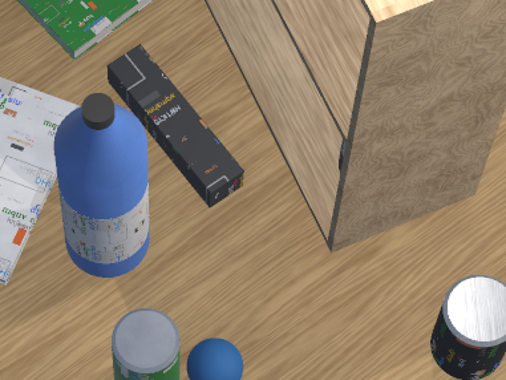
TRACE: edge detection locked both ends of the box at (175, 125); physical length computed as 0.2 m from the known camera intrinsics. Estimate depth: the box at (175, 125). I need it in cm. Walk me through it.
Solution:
Real size = 20.0 cm (given)
Endpoints: (120, 57), (230, 193)
Size in pixels = sqrt((230 - 120)^2 + (193 - 57)^2) = 175 px
Focal length: about 2010 px
Depth = focal length * real size / size in pixels = 2010 * 20.0 / 175 = 229.7 cm
